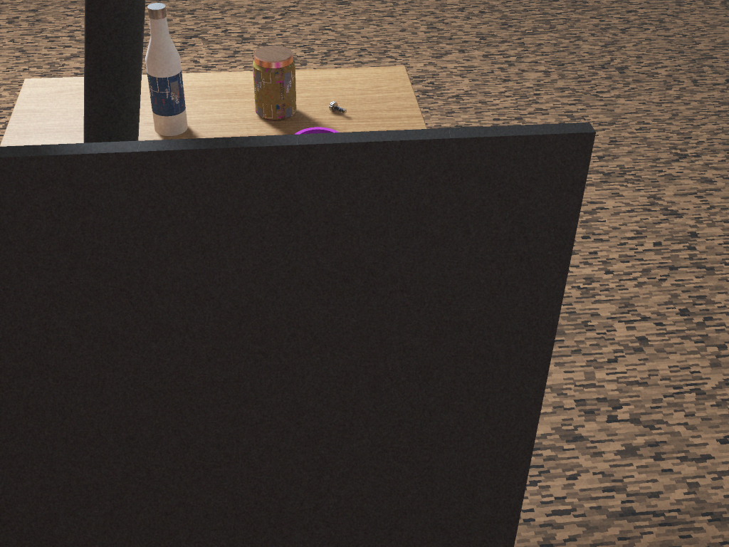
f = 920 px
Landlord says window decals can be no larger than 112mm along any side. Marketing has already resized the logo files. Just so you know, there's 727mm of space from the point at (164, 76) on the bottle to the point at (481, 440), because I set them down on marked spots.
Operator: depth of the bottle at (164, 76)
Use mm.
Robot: That's 1348mm.
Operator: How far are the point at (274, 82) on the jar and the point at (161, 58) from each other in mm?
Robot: 173mm
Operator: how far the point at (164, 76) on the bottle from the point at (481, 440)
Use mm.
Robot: 727mm, as you mentioned.
